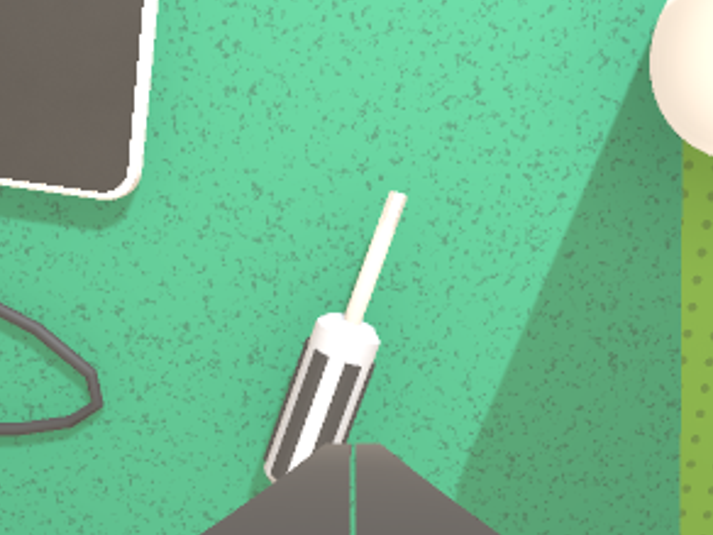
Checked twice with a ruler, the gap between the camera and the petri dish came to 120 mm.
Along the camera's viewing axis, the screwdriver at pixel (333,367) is 174 mm out.
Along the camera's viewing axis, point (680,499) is 209 mm out.
